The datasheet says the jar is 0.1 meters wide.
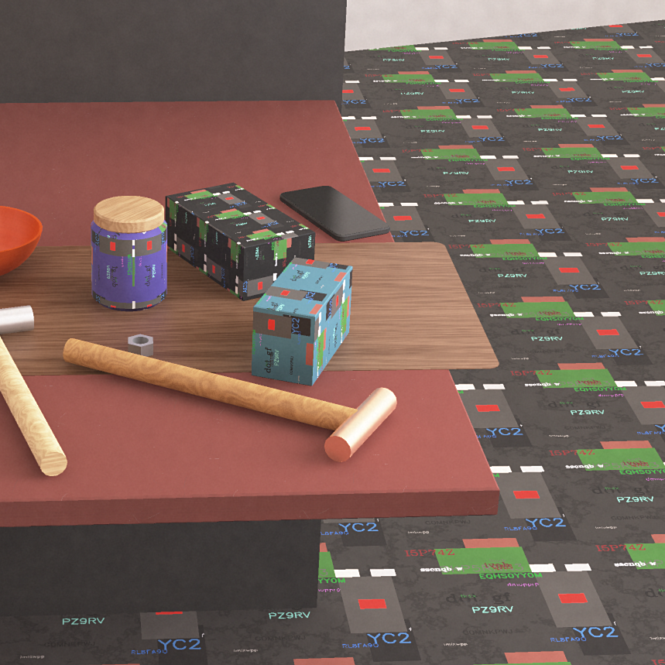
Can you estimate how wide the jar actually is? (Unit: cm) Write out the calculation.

True size ≈ 10.0 cm (given)
So the width is 10.0 cm.
